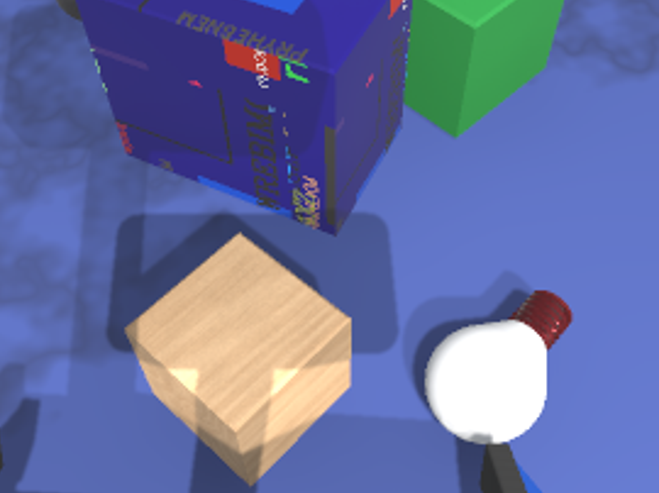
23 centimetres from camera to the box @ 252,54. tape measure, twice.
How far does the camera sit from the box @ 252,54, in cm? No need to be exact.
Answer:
23 centimetres.
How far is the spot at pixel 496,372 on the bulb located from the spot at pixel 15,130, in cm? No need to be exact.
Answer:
22 centimetres
